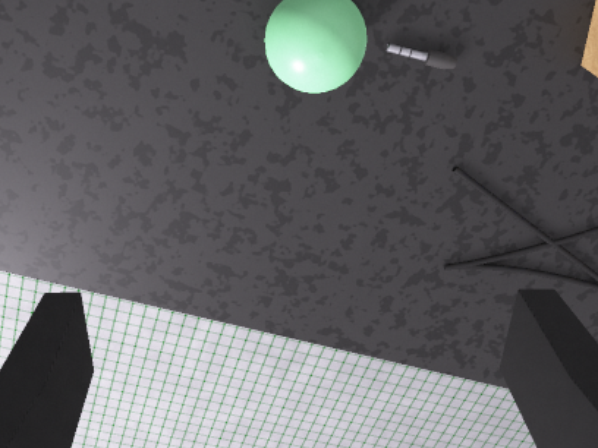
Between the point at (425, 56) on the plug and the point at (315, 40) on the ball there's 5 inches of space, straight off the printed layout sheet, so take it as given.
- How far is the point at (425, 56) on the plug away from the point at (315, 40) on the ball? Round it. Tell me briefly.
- It comes to 5 inches.
